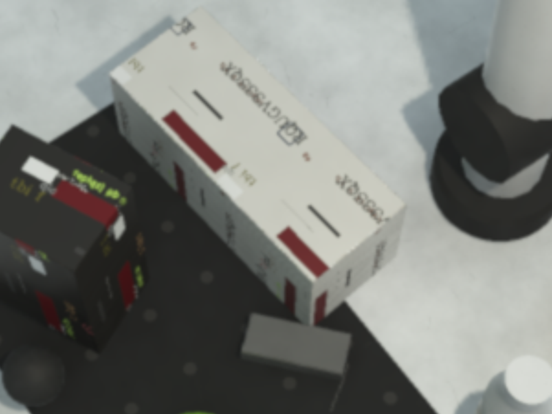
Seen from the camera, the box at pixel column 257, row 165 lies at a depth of 96.2 centimetres.
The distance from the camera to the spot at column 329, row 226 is 94.3 centimetres.
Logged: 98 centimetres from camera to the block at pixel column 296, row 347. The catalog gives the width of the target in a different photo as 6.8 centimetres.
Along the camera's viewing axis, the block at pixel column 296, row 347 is 98 centimetres out.
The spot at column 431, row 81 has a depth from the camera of 109.1 centimetres.
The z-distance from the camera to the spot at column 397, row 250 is 101.4 centimetres.
